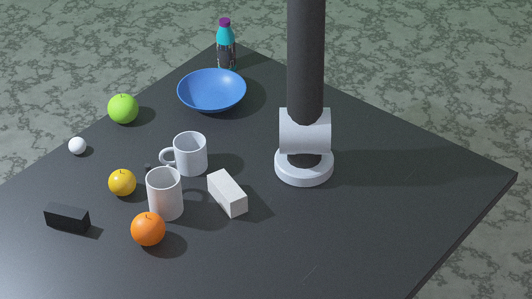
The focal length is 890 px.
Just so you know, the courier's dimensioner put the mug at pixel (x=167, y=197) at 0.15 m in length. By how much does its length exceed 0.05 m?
0.1 m
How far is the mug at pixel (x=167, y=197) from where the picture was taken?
2.37 m
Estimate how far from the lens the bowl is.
2.86 m
